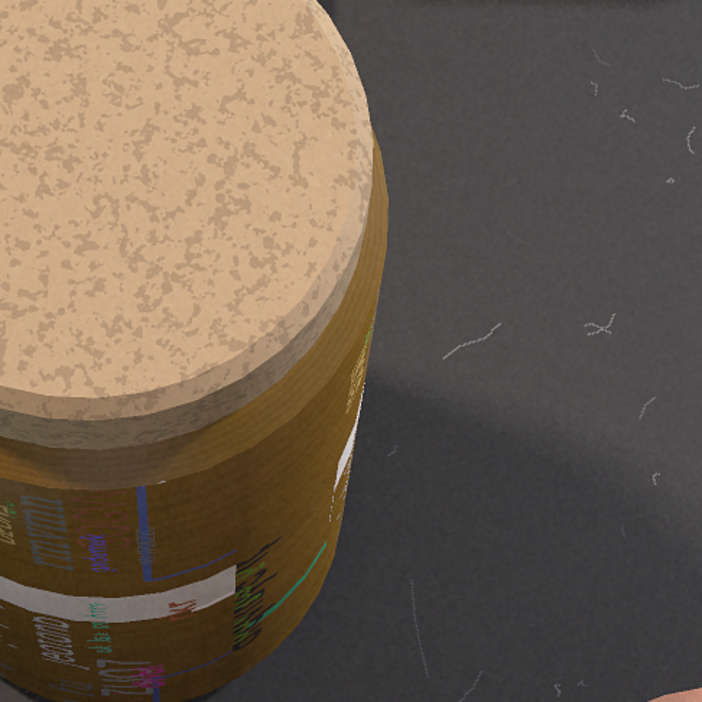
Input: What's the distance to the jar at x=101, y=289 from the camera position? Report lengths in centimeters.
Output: approx. 32.6 cm
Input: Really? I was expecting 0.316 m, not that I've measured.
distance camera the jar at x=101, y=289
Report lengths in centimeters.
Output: approx. 32.6 cm
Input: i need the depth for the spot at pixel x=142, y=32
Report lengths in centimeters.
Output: approx. 33.6 cm
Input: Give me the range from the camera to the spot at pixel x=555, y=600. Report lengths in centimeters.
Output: approx. 46.9 cm
